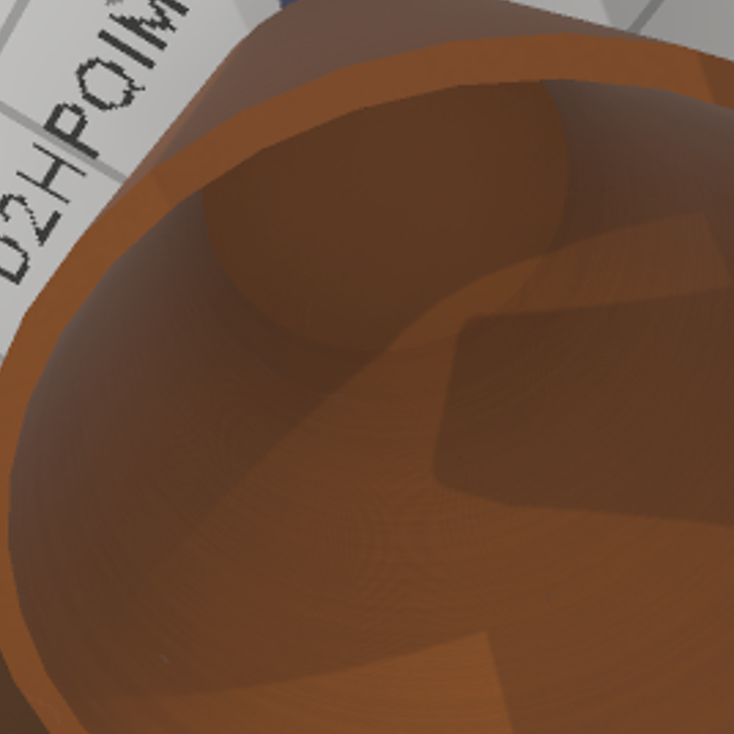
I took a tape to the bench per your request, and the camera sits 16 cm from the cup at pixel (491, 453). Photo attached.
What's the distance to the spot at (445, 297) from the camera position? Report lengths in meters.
0.178 m

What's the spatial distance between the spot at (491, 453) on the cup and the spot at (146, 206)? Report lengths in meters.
0.09 m

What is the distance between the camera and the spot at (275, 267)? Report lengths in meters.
0.173 m

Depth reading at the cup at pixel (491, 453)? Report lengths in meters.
0.16 m

